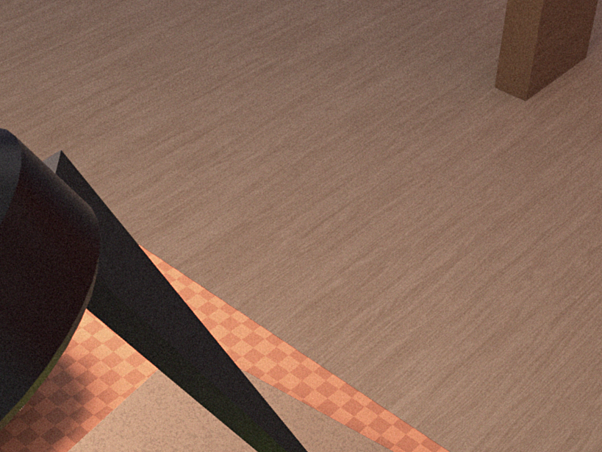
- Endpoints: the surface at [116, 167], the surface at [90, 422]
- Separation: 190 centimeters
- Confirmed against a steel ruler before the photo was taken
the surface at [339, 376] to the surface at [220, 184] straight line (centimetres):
68
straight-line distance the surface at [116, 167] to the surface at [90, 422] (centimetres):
190
